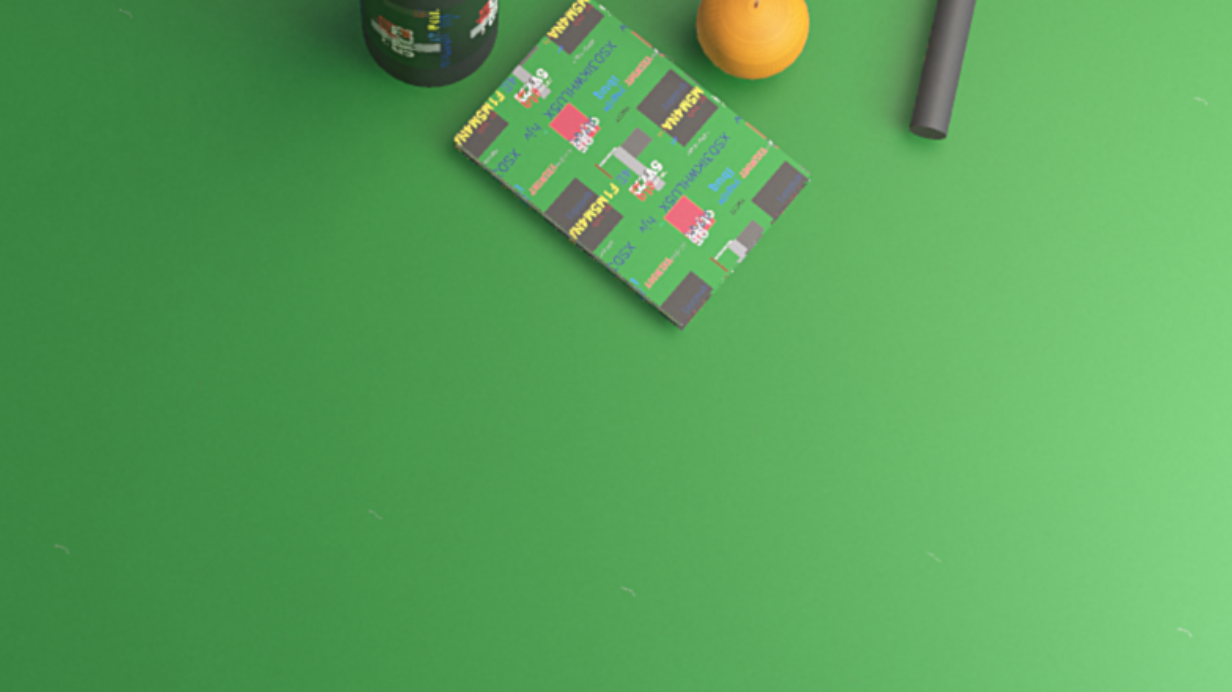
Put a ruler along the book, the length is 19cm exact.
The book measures 13cm across.
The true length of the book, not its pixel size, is 19cm.
